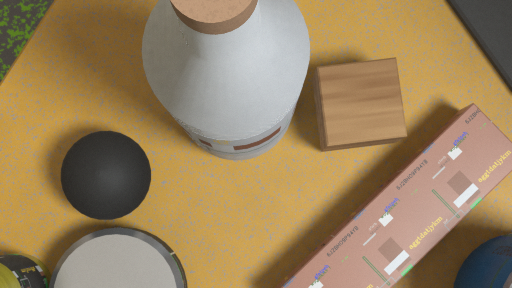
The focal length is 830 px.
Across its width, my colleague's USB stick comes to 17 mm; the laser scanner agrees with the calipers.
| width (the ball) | 55 mm. |
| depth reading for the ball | 501 mm. |
